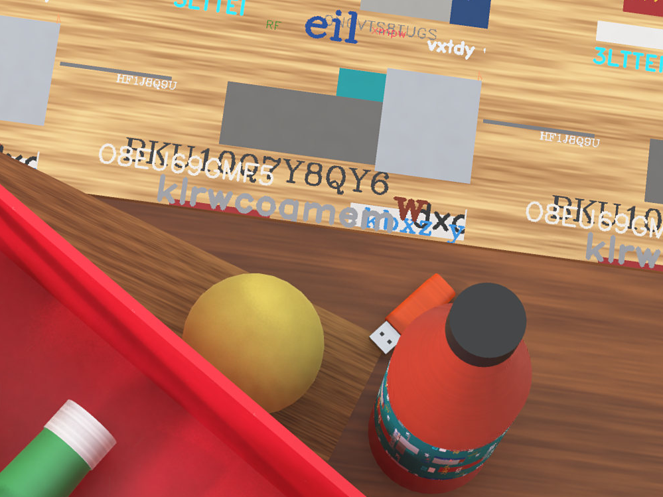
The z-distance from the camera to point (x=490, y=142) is 1.844 m.
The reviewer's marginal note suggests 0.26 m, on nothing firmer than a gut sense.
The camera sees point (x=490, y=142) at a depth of 1.844 m.
